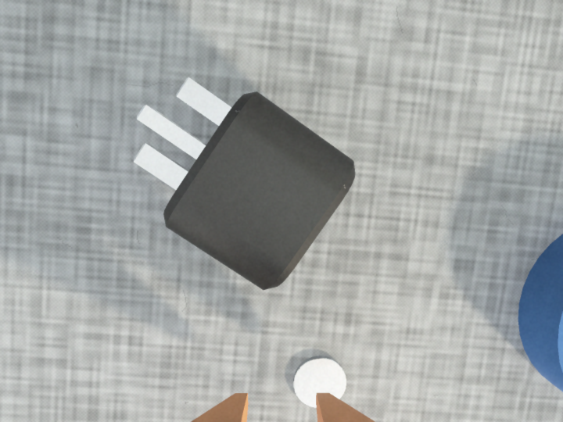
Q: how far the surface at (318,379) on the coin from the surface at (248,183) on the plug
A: about 8.3 cm
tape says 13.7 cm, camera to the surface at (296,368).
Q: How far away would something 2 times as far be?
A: 27.4 cm
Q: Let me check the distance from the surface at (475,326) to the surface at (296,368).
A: about 6.3 cm
